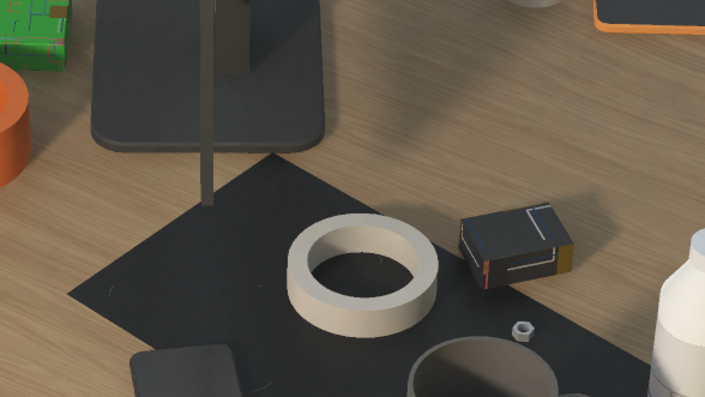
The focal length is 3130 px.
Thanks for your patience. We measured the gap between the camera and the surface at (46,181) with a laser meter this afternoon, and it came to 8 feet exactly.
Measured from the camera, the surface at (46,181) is 8 feet away.
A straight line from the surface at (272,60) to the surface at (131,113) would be 0.4 feet long.
